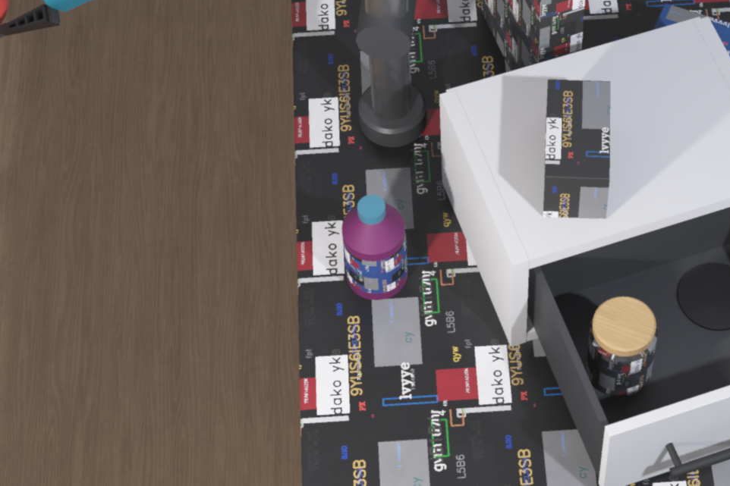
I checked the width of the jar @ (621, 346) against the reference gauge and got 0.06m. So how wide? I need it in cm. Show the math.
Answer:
Actual size ≈ 6.0 cm (as stated)
There's nothing to calculate: the width is 6.0 cm.
